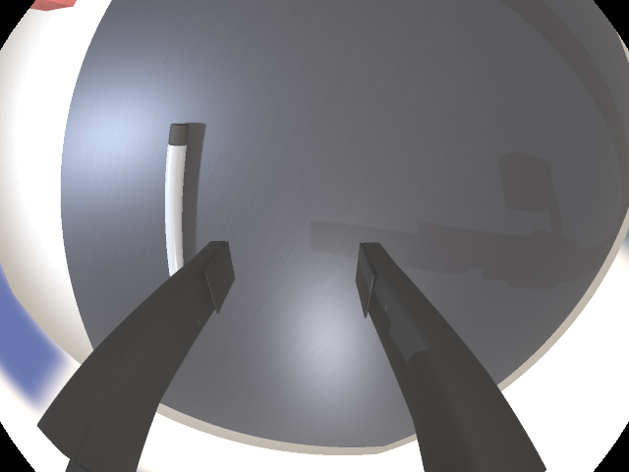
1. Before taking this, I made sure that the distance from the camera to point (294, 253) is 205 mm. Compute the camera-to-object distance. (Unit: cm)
20.5
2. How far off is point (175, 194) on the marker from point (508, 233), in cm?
34.8
